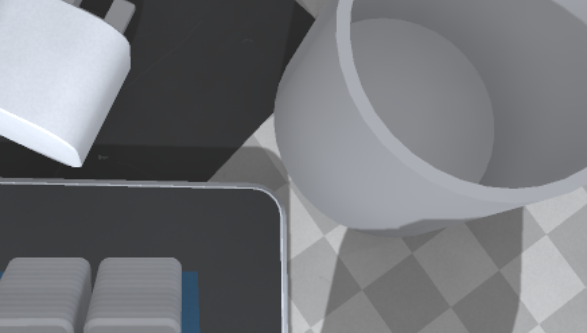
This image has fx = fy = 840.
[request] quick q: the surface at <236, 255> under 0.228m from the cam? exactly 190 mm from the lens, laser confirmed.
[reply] yes
